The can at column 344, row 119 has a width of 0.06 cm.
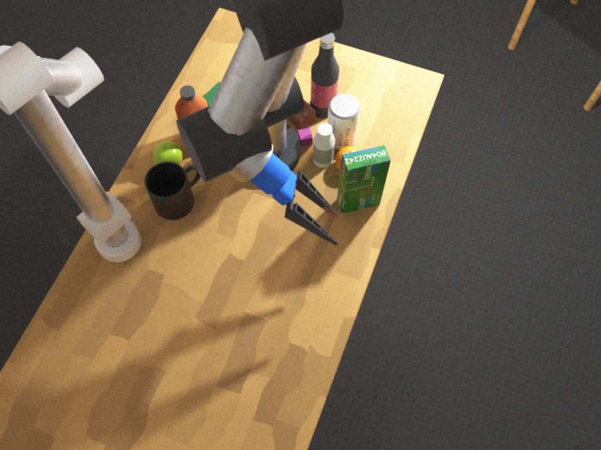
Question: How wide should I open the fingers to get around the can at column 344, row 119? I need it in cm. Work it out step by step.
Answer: 0.06 cm can't be right, so I'll go by the picture.
Depth ~ 131.9 cm
Edges: (327, 120), (357, 123)
Apparent size = sqrt((357 - 327)**2 + (123 - 120)**2) = 30 px
Focal length ~ 630 px
Actual size = depth * apparent size / focal length = 131.9 * 30 / 630 = 6.3 cm
